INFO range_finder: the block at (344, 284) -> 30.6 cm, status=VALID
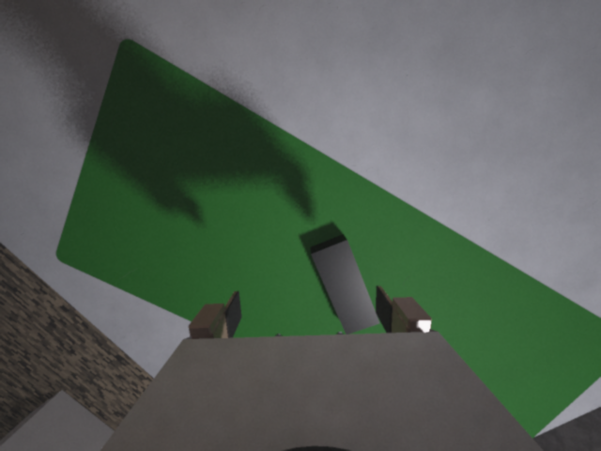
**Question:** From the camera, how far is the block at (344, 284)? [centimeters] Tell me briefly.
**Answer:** According to the information above, 30.6 cm.

